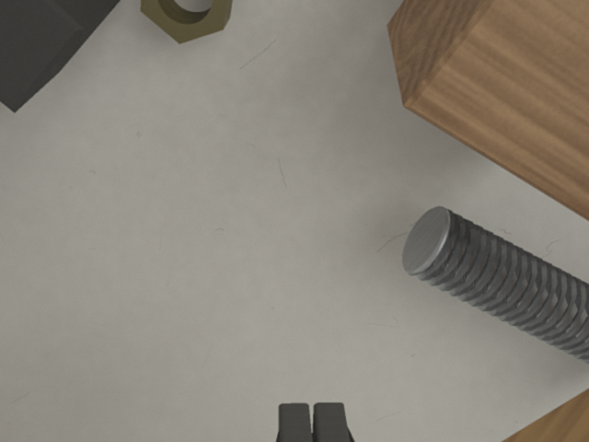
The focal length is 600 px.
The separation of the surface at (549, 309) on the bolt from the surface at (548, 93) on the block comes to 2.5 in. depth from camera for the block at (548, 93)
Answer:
3.4 in
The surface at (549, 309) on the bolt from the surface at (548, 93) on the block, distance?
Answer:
2.5 in
